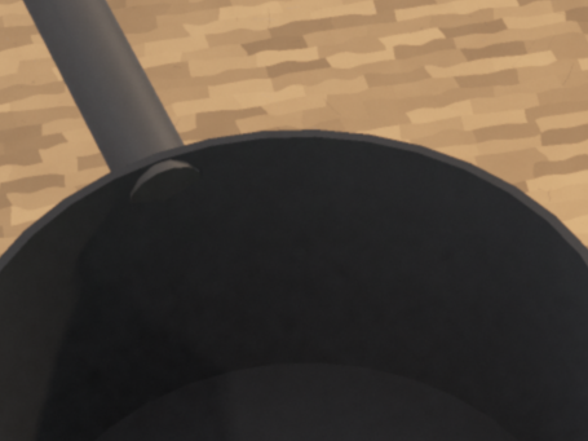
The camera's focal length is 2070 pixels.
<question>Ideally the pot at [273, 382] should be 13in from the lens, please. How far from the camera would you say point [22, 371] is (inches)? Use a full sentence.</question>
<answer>Point [22, 371] has a depth from the camera of 22in.</answer>
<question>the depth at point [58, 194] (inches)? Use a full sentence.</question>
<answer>In camera coordinates, point [58, 194] has a depth of 73in.</answer>
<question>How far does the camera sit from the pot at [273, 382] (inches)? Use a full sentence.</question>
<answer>The camera sees the pot at [273, 382] at a depth of 24.5in.</answer>
